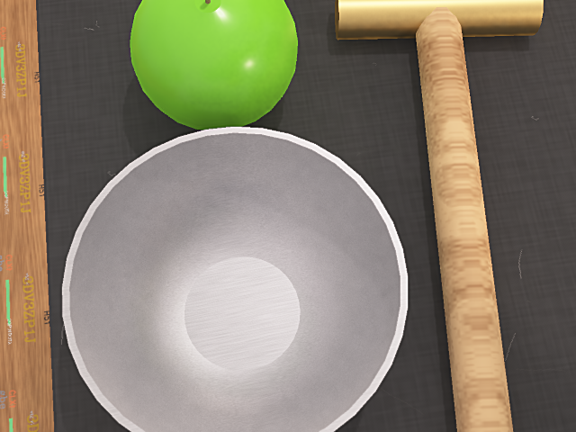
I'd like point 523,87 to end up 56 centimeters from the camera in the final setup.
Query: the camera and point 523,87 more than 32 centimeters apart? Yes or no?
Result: Yes
